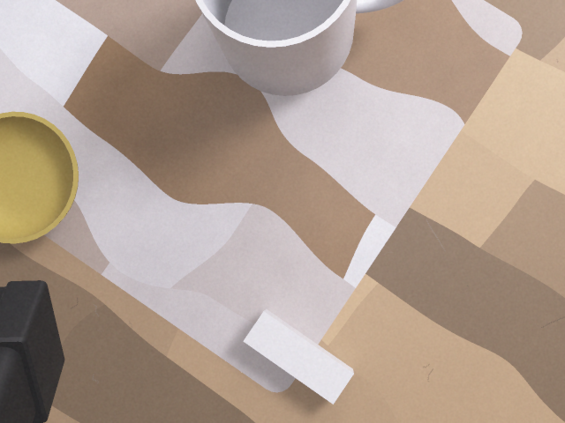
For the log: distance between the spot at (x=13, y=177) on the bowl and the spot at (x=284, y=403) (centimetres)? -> 22.1 cm.
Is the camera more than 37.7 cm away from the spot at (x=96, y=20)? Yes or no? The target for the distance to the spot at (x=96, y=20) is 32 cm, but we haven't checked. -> Yes.
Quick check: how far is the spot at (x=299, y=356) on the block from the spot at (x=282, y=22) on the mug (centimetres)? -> 20.5 cm.
